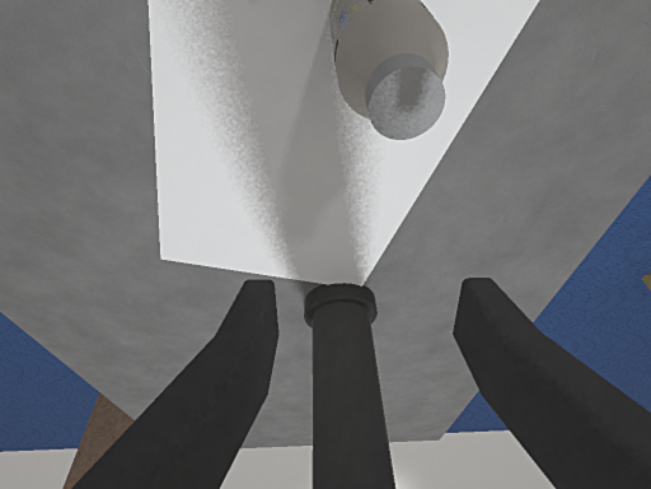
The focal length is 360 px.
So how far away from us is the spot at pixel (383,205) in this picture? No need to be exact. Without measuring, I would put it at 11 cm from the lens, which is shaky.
I'd estimate 33 cm.
